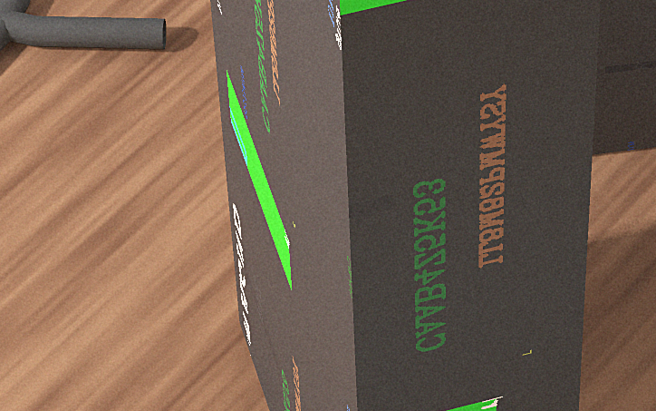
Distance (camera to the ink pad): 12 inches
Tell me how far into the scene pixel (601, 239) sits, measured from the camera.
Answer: 22.9 inches.
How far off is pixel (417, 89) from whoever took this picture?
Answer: 15.5 inches.
